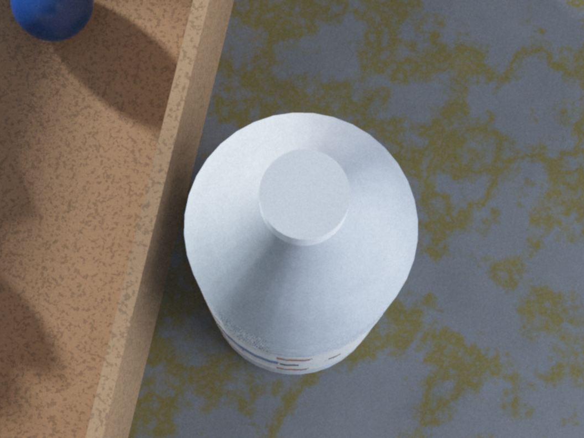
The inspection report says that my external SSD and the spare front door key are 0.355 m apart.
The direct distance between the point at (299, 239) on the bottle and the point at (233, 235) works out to 0.05 m.
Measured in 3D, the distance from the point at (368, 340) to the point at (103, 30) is 0.215 m.
